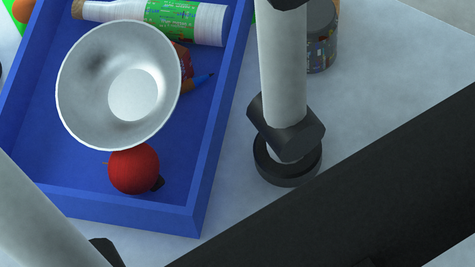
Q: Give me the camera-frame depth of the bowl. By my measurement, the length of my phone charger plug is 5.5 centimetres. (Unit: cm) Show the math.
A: Real span ~ 17.0 cm
Opposite edges: (55, 85), (181, 85)
Span in pixels = 181 - 55 = 126 px
Focal length ~ 870 px
Depth = focal length * real span / span in pixels = 870 * 17.0 / 126 = 117.4 cm
